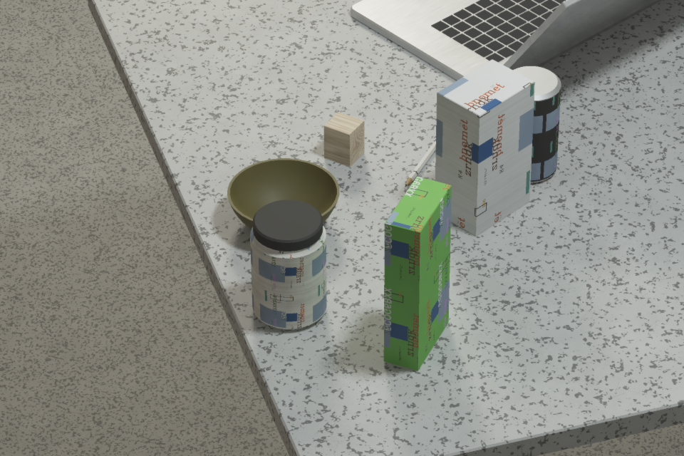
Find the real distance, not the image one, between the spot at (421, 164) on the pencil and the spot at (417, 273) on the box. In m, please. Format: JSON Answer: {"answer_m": 0.38}
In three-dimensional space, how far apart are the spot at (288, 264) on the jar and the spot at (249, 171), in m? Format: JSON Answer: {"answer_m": 0.25}
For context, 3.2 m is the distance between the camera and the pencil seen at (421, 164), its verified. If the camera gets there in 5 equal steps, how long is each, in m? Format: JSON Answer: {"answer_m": 0.64}
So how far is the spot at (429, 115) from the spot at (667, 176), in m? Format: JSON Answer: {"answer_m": 0.29}
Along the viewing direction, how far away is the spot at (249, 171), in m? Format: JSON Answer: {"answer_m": 3.14}
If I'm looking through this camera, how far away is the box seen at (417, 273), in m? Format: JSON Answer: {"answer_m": 2.84}
